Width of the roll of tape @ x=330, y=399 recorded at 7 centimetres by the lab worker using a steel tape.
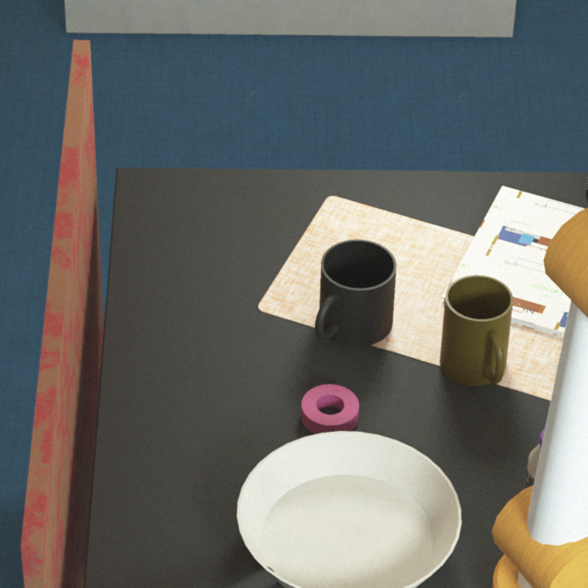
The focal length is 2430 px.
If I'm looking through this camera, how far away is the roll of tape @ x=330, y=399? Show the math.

Actual size ≈ 7.0 cm (given)
Opposite edges: (301, 409), (358, 409)
Size in pixels = 358 − 301 = 57 px
Depth = focal length × actual size ÷ size in pixels = 2430 × 7.0 ÷ 57 = 298.4 cm
